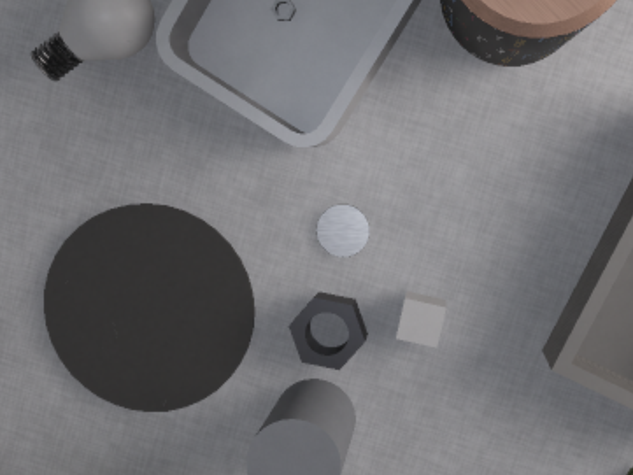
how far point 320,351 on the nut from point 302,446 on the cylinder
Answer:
~5.9 cm
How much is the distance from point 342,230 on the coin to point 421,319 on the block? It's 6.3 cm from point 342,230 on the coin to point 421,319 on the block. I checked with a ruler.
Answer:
6.3 cm
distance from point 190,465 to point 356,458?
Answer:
~9.2 cm
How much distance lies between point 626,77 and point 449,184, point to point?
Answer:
~10.4 cm
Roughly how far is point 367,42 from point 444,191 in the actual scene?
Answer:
~8.4 cm
